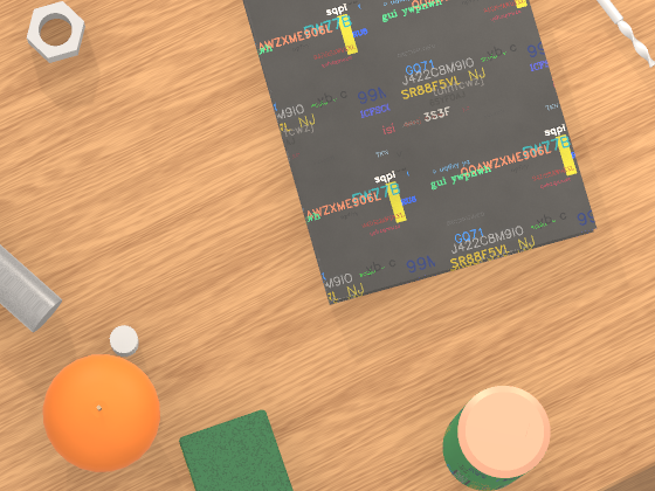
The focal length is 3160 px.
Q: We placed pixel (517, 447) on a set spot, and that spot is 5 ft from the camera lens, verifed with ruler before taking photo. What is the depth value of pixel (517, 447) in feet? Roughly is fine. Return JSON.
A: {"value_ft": 5}
